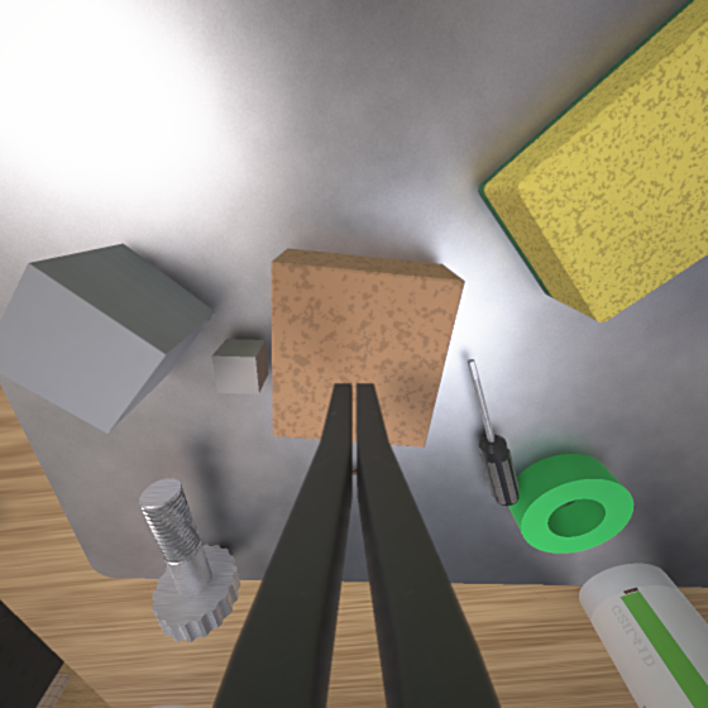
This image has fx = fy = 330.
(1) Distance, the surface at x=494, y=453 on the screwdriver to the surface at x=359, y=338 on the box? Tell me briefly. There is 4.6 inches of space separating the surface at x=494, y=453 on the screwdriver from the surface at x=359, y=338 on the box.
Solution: Straight line: 4.6 inches.
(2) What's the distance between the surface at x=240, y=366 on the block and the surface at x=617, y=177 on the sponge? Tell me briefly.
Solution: 6.5 inches
